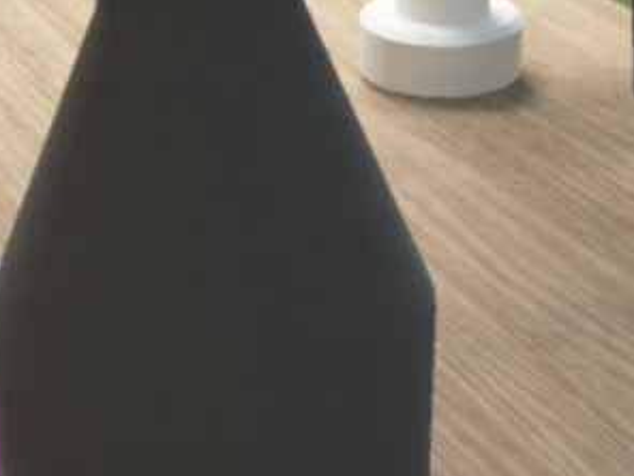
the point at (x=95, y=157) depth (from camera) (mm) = 250
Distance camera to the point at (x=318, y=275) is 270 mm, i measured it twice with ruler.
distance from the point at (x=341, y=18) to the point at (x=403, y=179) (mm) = 239
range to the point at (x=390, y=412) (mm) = 283
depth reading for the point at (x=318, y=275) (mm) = 270
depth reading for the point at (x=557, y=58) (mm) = 975
